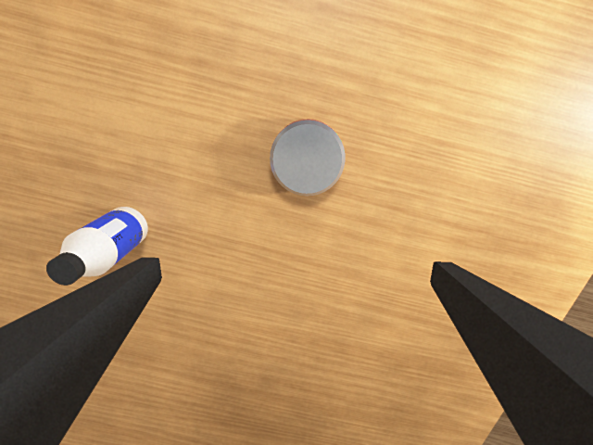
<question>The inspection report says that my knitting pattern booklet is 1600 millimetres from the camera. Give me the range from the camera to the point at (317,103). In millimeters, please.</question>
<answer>approximately 375 millimetres</answer>
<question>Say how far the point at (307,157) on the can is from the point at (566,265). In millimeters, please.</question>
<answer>approximately 383 millimetres</answer>
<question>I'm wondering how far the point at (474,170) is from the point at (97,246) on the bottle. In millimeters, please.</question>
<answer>approximately 439 millimetres</answer>
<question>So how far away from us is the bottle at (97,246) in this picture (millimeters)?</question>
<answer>approximately 342 millimetres</answer>
